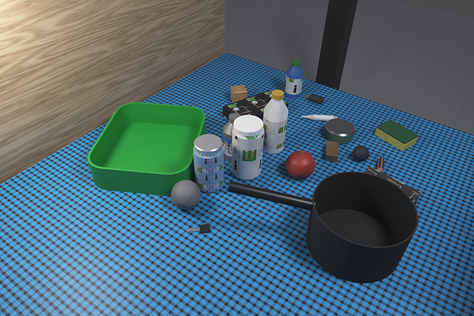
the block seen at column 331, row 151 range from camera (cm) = 104.5
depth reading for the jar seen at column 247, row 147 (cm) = 90.9
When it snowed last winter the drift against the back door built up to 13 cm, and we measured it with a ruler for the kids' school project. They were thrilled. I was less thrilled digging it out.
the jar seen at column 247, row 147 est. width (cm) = 7.2
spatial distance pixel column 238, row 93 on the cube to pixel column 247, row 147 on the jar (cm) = 36.1
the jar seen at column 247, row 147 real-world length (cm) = 15.8
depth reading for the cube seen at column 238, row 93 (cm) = 122.3
